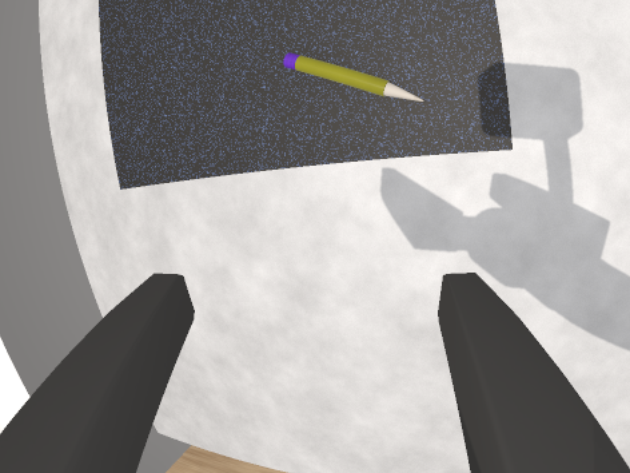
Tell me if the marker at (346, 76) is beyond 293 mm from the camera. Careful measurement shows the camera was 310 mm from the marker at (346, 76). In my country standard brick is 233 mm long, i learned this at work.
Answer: Yes
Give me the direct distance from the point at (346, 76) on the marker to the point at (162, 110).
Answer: 238 mm
